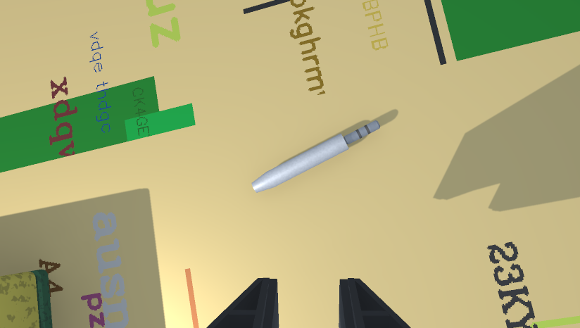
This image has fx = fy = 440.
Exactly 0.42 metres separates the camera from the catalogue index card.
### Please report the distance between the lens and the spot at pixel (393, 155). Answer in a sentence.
The z-distance from the camera to the spot at pixel (393, 155) is 0.163 metres.

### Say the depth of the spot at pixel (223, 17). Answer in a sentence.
Relative to the camera, the spot at pixel (223, 17) sits at a depth of 0.184 metres.

